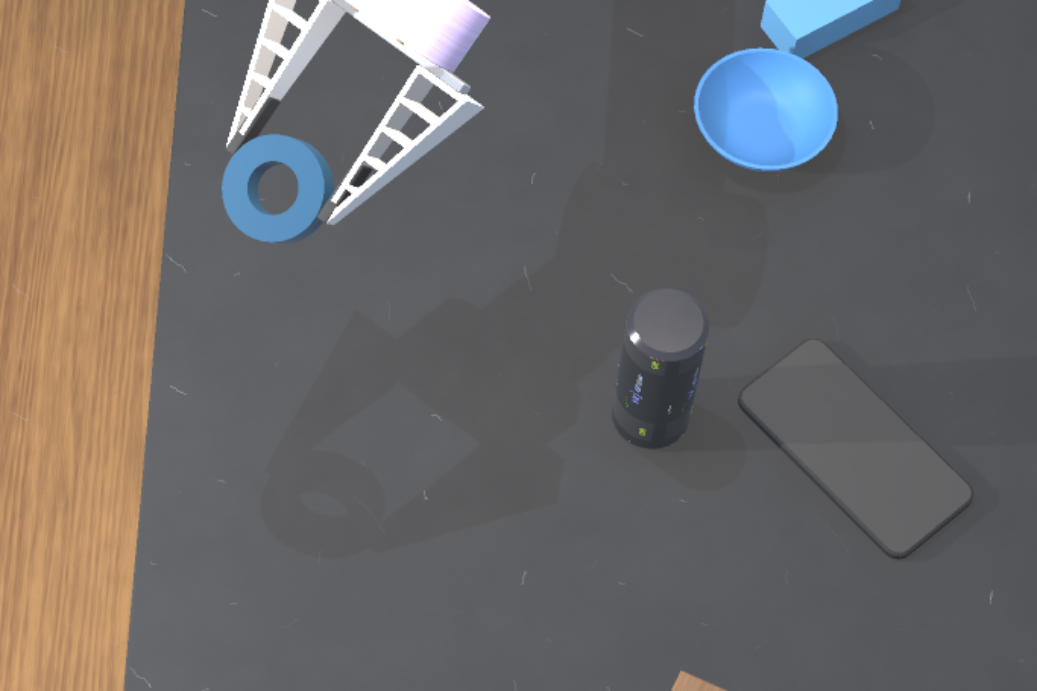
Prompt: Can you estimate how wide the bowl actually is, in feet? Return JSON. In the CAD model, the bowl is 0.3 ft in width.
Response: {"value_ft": 0.3}

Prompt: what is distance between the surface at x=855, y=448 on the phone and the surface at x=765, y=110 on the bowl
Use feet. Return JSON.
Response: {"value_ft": 0.8}

